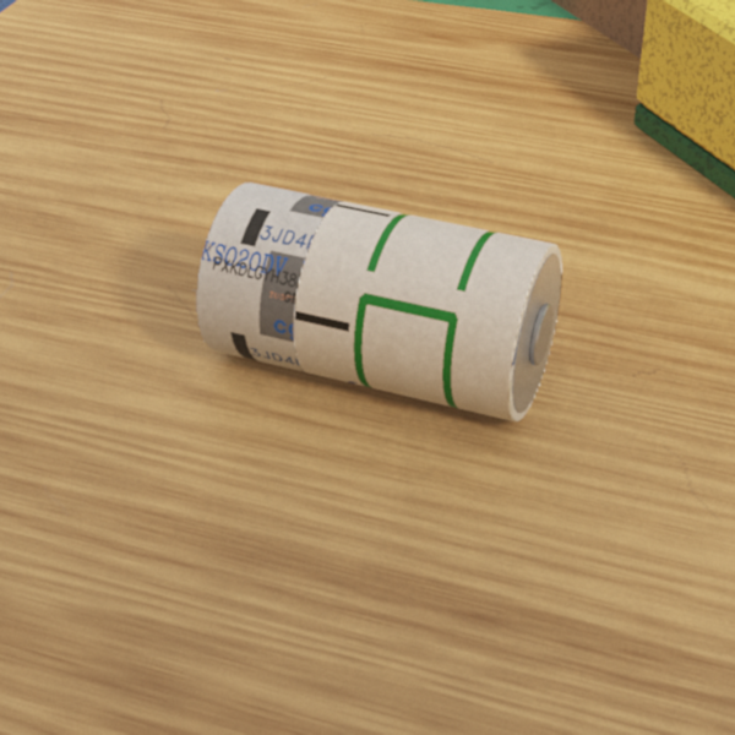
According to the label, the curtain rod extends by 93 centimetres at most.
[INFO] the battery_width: 3 centimetres.
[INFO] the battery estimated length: 7 centimetres.
